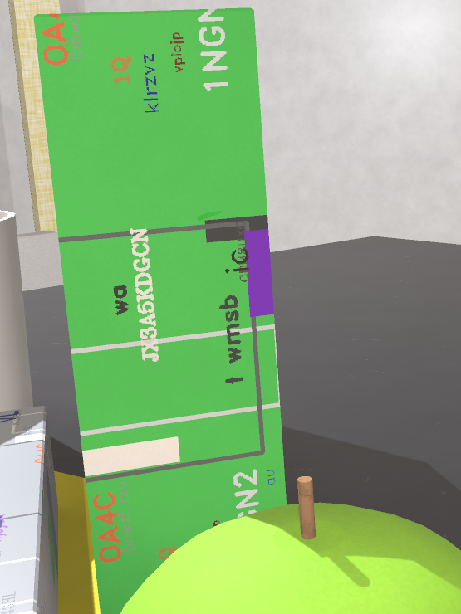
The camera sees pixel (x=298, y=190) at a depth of 283.6 cm.
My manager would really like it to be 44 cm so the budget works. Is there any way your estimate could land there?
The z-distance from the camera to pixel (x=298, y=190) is 283.6 cm.
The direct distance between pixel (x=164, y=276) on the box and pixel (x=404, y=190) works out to 258.3 cm.
